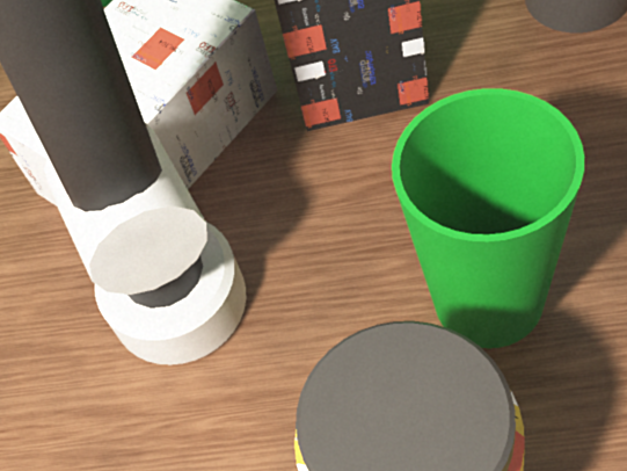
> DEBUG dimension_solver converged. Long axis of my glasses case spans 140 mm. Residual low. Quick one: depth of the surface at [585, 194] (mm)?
About 523 mm
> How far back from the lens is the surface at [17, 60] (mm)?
About 347 mm
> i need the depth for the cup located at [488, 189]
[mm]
About 470 mm
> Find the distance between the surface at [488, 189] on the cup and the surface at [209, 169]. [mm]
About 169 mm
